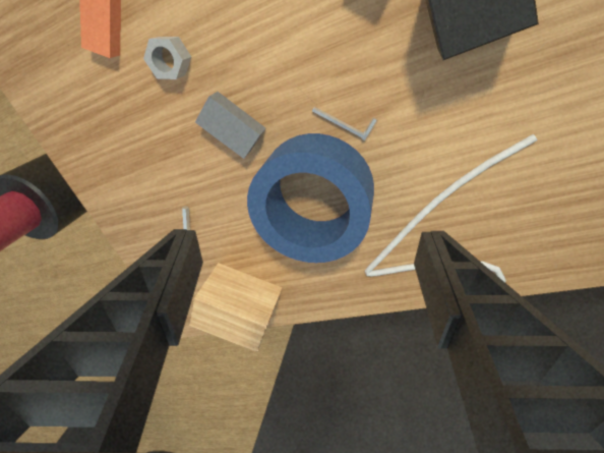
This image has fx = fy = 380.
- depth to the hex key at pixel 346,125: 33cm
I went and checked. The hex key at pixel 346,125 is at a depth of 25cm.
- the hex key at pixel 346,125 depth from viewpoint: 25cm
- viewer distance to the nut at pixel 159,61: 25cm
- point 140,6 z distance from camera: 24cm
